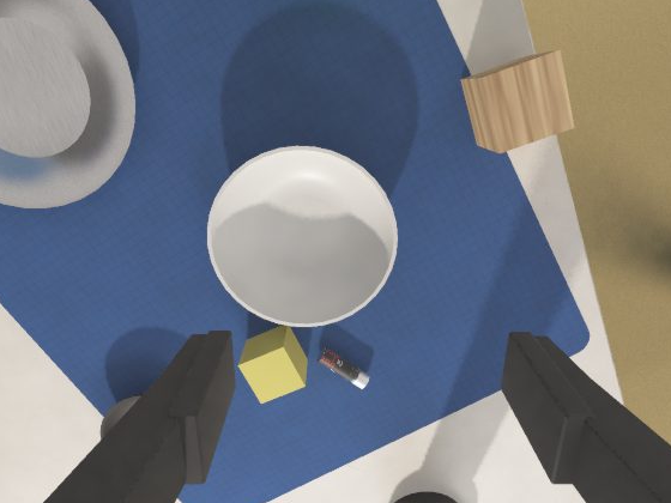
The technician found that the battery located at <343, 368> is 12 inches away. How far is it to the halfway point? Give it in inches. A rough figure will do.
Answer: 6
